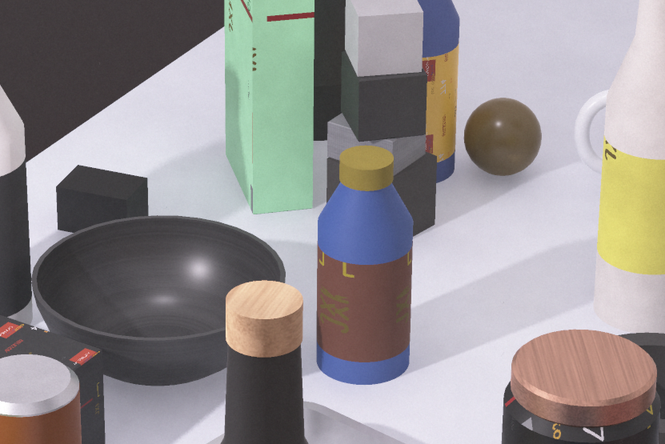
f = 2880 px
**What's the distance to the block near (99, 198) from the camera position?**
1.77 m

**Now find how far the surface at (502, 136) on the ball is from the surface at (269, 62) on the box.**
0.17 m

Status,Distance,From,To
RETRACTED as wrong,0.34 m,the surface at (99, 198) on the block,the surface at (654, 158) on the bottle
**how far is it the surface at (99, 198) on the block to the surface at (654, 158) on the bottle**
0.35 m

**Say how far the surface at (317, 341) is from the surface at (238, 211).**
0.19 m

